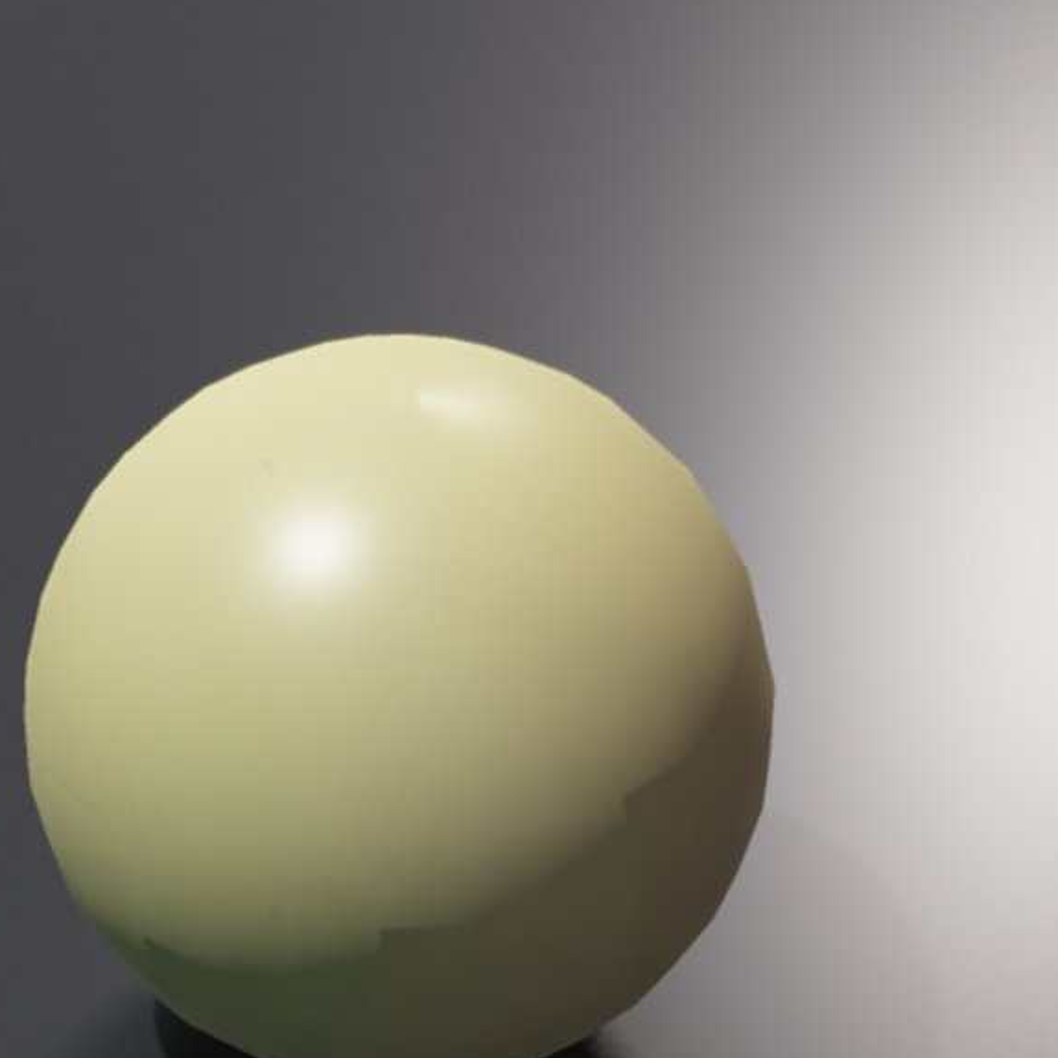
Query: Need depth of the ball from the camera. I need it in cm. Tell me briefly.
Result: The distance from the camera to the ball is 21.4 centimeters.
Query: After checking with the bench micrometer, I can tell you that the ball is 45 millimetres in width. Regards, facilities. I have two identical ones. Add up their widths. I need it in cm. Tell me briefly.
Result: Going by the figure you gave, it's 9 centimeters.
